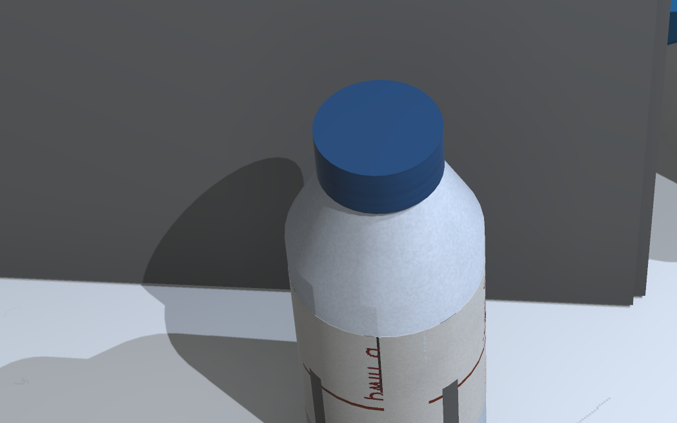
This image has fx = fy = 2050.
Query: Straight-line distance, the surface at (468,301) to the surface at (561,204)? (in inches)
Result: 2.5 in
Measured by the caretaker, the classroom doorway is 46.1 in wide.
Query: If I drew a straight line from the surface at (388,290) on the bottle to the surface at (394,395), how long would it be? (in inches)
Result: 1.5 in
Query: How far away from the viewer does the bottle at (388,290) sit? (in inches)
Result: 18.8 in
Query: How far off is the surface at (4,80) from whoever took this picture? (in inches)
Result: 20.9 in
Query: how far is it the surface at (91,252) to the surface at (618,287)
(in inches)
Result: 5.9 in
